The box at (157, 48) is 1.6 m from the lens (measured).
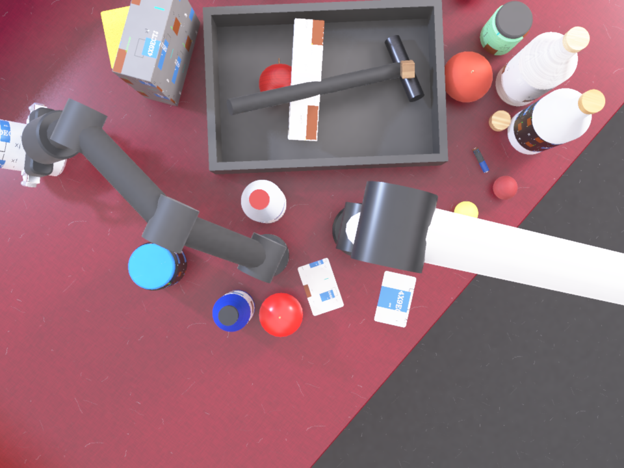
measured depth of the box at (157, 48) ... 1.6 m
